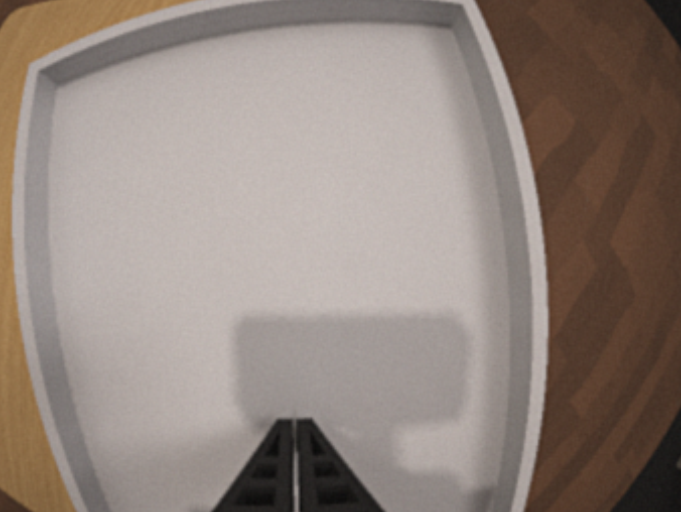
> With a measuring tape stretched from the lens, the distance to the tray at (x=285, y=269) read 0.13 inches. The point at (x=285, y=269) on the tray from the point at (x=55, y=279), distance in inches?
3.4 inches
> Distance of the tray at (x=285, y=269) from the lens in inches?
It looks closer to 4 inches, so I'd double-check that 0.13 inches.
